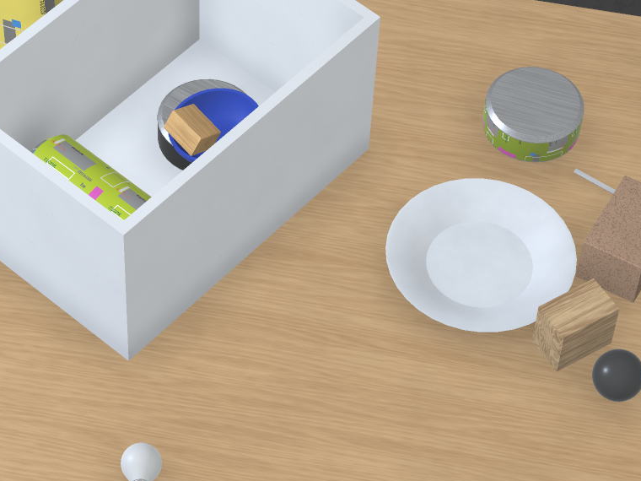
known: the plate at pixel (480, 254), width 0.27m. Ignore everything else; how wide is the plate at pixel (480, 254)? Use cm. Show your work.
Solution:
Physical span = 27.0 cm (given)
So the width is 27.0 cm.
